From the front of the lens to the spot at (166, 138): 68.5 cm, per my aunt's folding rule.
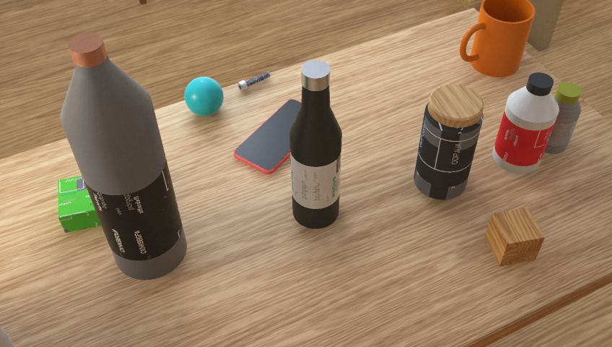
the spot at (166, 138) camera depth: 68.5 cm.
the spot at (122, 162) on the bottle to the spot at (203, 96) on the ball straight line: 22.9 cm.
